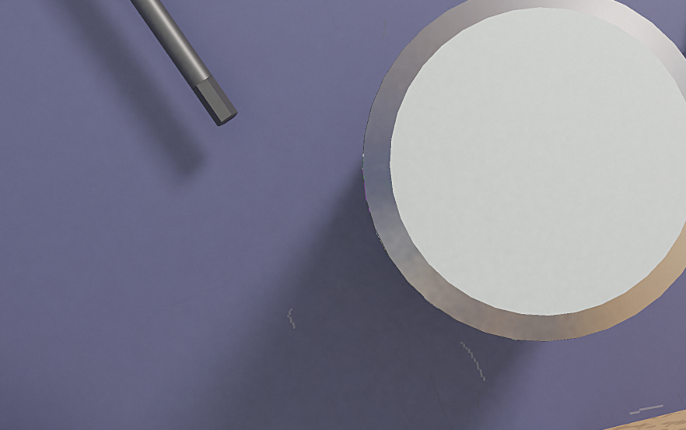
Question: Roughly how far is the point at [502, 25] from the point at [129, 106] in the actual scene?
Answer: 15.3 centimetres

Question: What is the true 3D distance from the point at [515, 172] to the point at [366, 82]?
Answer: 13.8 centimetres

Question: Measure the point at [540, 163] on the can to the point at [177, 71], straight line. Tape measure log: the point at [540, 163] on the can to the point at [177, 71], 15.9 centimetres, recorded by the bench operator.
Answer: 15.9 centimetres

